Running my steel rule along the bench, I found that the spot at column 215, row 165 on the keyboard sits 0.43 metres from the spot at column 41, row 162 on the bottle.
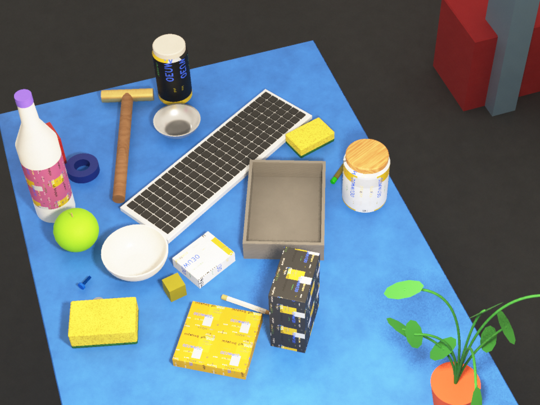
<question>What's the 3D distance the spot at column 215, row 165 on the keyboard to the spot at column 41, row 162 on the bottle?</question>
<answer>0.43 metres</answer>
